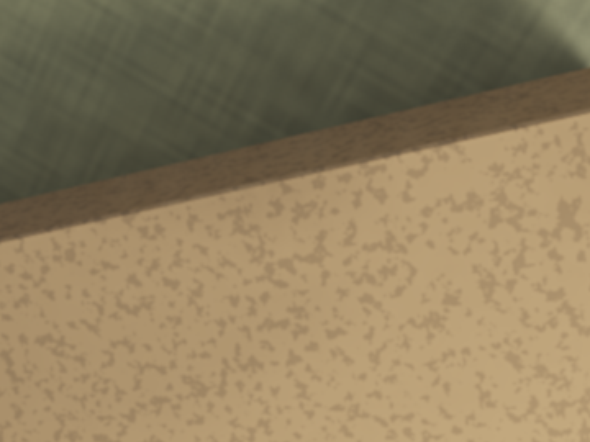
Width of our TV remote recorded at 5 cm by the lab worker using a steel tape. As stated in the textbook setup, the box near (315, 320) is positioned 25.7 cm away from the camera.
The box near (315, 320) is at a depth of 25.7 cm.
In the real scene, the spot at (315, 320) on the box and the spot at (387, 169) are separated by 5.3 cm, point to point.
